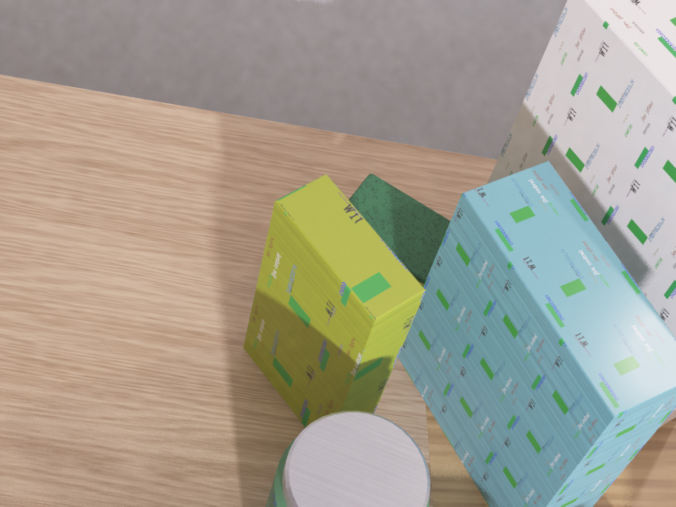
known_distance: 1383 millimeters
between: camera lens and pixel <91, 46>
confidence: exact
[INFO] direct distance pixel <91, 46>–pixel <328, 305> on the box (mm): 679
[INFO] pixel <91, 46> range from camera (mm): 1383
